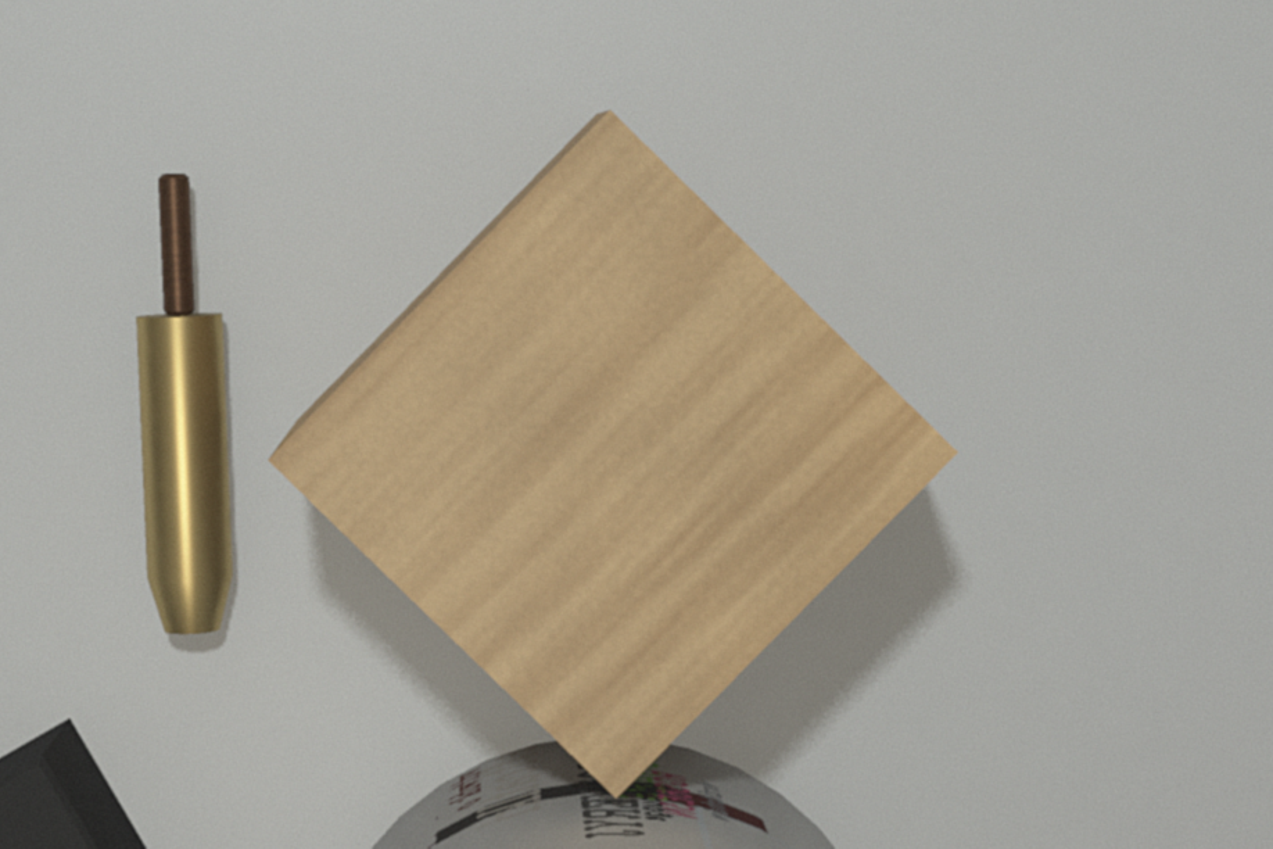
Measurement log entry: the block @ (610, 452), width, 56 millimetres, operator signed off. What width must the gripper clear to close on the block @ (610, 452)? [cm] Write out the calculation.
Actual size ≈ 5.6 cm, as given
There's nothing to calculate: the width is 5.6 cm.
